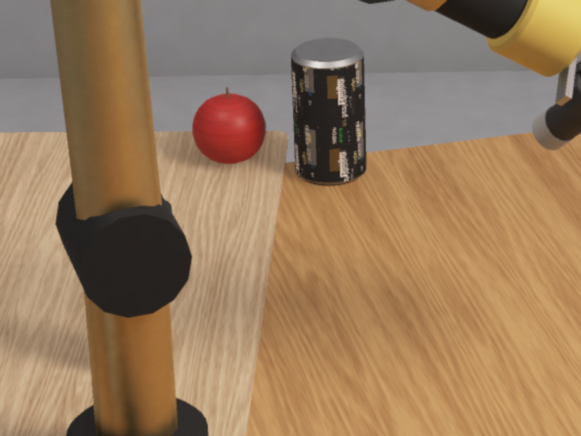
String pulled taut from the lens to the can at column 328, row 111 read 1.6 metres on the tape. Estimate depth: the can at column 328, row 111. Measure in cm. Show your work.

Depth ≈ 160.0 cm (given)
So the depth is 160.0 cm.
